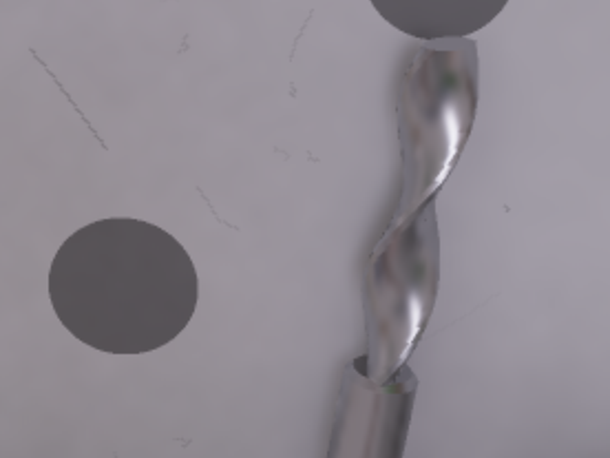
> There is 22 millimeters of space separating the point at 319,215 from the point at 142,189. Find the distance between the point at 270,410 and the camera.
~228 millimeters
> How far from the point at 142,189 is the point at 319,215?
22 millimeters
